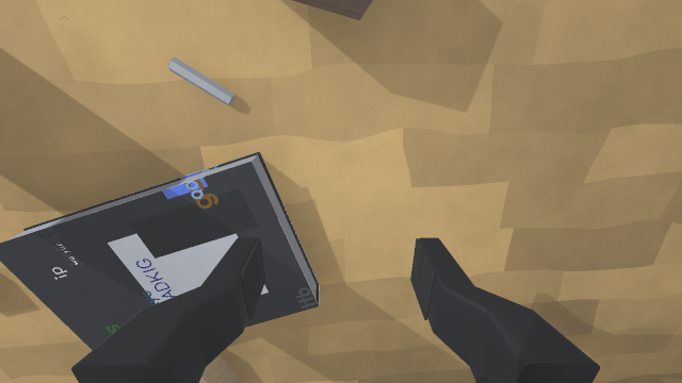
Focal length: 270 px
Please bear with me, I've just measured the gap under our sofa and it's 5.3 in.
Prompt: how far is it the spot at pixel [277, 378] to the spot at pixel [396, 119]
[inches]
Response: 11.1 in.

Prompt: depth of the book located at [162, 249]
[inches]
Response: 7.2 in.

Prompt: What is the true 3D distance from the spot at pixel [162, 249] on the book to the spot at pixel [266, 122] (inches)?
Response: 4.4 in.

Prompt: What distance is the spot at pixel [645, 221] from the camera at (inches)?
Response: 9.1 in.

